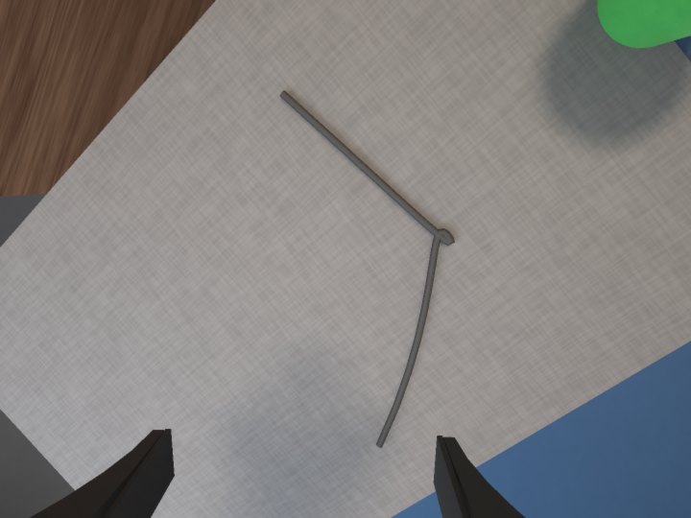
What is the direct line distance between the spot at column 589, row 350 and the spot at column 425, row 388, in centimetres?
It comes to 12.3 cm.
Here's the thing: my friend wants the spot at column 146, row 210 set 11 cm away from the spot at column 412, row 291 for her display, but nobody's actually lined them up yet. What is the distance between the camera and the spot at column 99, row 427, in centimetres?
It's about 40.6 cm away.
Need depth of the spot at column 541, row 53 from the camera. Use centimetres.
Around 28.1 cm.
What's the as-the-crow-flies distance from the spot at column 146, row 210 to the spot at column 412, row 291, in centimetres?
My estimate is 22.4 cm.
